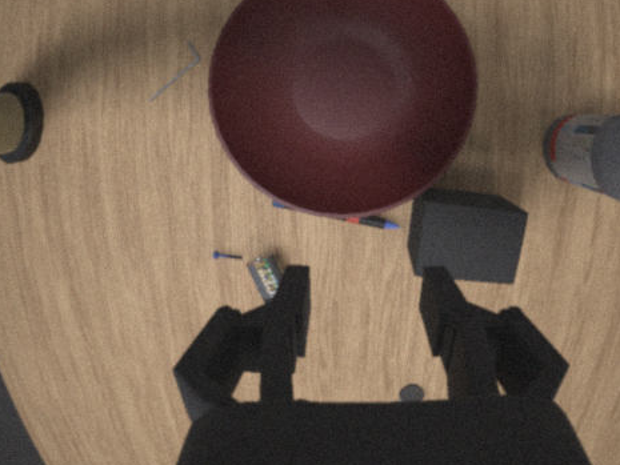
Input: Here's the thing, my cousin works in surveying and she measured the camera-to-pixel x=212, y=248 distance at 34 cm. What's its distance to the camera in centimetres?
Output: 34 cm.
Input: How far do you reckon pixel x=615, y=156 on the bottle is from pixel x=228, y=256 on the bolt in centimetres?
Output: 30.3 cm.
